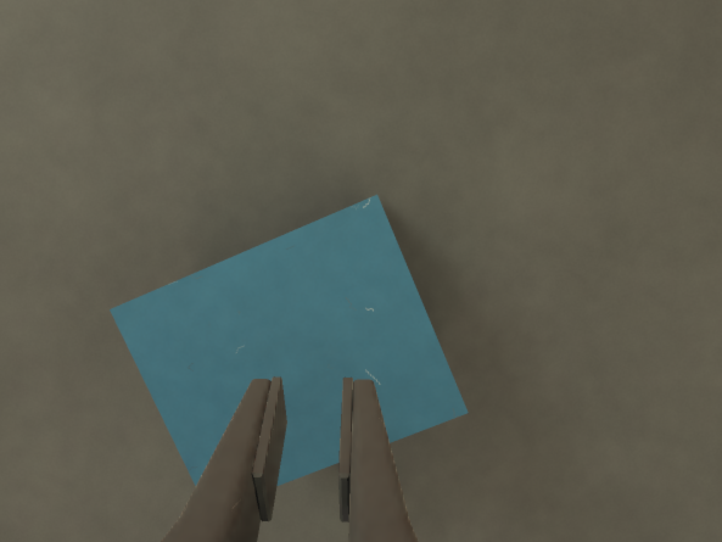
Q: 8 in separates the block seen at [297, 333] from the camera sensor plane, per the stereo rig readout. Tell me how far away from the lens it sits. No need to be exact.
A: 8 in.
